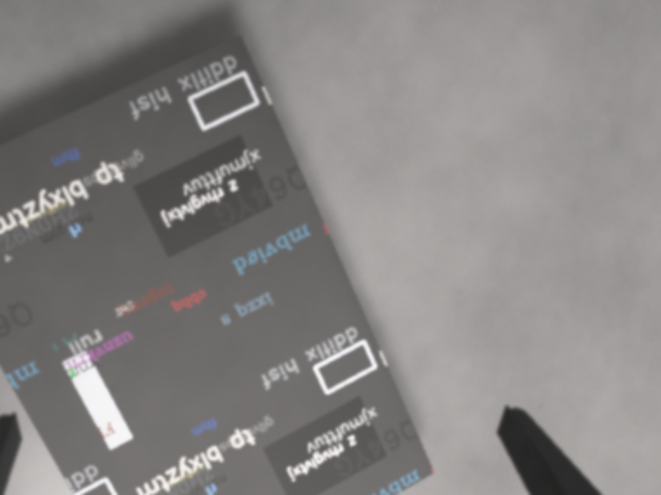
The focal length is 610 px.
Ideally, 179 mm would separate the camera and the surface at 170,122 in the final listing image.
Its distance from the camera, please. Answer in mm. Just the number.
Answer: 210
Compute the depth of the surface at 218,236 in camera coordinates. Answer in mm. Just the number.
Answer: 219
